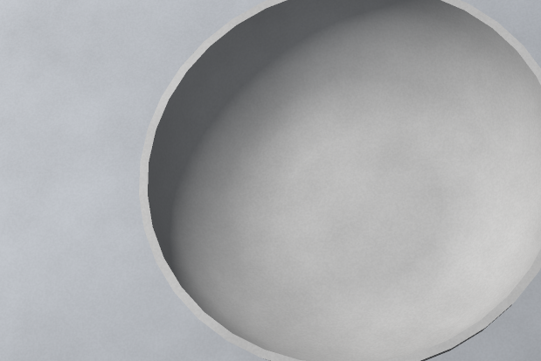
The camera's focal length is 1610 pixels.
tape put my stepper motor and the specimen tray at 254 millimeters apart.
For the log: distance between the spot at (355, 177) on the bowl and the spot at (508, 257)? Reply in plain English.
Going straight from the spot at (355, 177) on the bowl to the spot at (508, 257) covers 67 millimeters.
